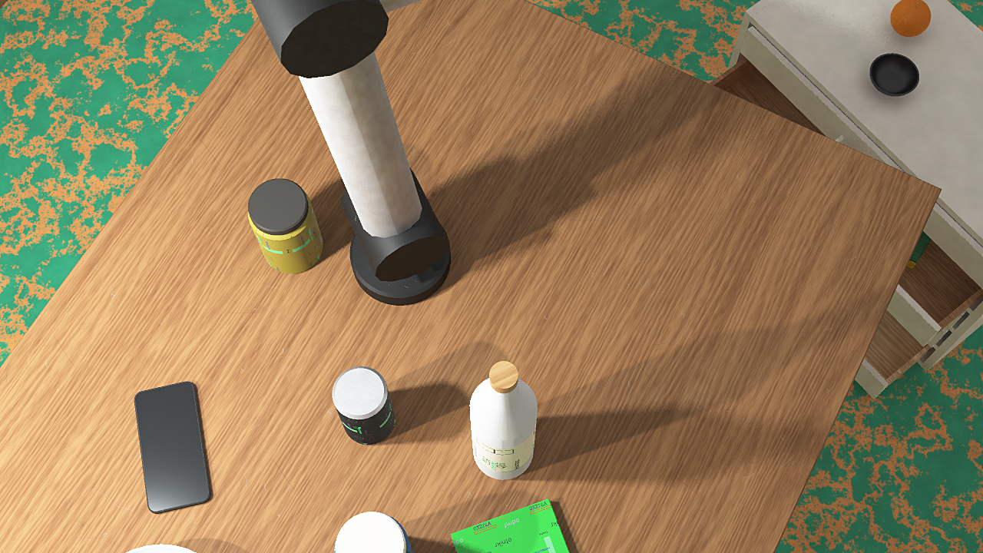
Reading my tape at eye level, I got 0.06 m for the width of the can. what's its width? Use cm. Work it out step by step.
True span = 6.0 cm (your figure)
Answer: 6.0 cm
